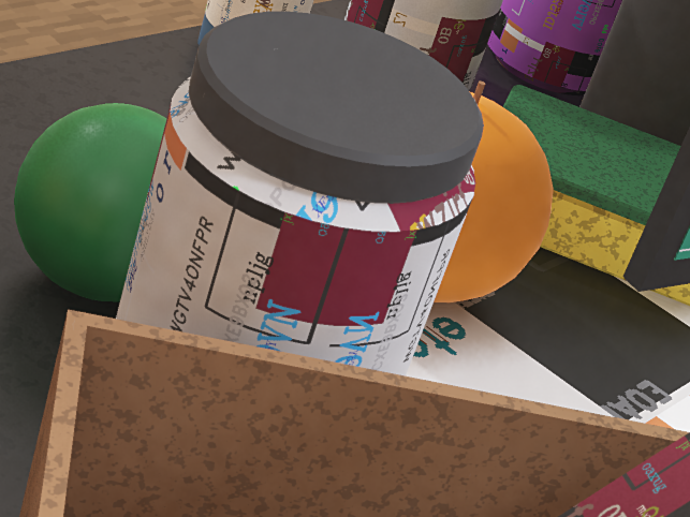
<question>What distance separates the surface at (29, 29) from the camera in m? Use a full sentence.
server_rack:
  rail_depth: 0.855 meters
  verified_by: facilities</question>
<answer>The depth of the surface at (29, 29) is 2.035 meters.</answer>
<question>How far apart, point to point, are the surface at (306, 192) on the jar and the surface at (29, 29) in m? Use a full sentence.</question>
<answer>Taking depth into account, the surface at (306, 192) on the jar and the surface at (29, 29) are 1.659 meters apart.</answer>
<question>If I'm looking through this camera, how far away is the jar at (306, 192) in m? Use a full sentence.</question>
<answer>The distance from the camera to the jar at (306, 192) is 0.439 meters.</answer>
